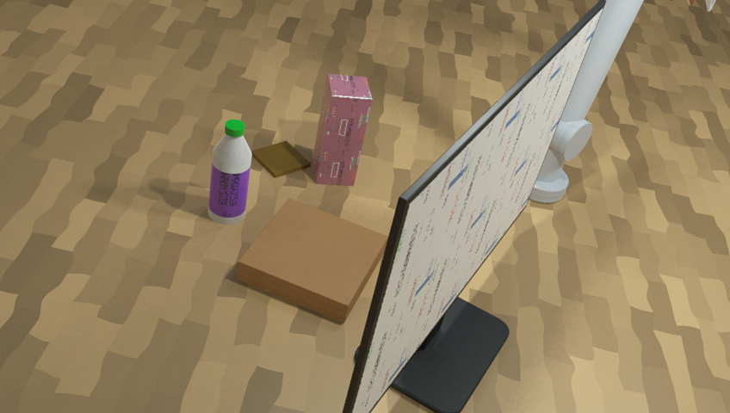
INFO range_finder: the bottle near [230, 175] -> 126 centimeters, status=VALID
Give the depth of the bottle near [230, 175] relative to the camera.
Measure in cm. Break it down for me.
Depth ~ 126.0 cm (your figure)
There's nothing to calculate: the depth is 126.0 cm.
